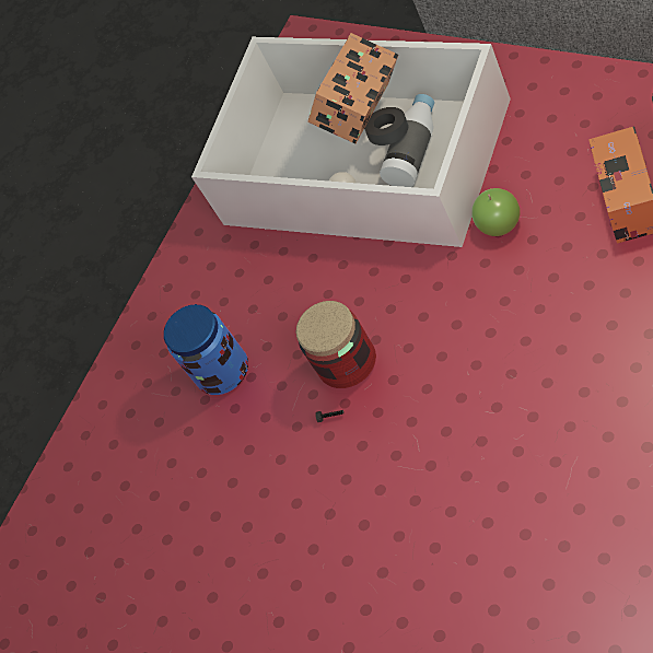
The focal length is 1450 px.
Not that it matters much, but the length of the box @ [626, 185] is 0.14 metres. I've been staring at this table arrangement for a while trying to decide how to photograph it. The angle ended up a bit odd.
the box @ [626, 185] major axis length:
0.14 metres.
